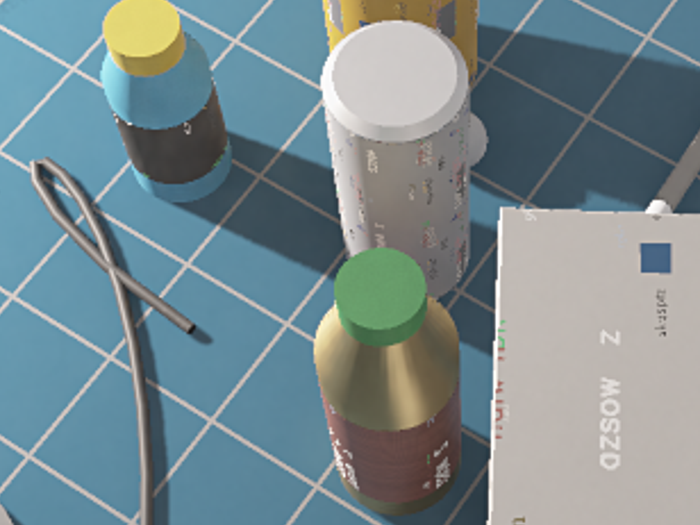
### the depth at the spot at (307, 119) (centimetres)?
72.7 cm.

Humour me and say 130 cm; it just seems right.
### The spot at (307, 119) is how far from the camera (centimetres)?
72.7 cm.

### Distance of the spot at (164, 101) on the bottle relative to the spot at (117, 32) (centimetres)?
3.3 cm.

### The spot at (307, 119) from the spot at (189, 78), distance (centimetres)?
9 cm.

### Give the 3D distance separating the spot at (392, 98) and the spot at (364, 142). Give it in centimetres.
1.8 cm.

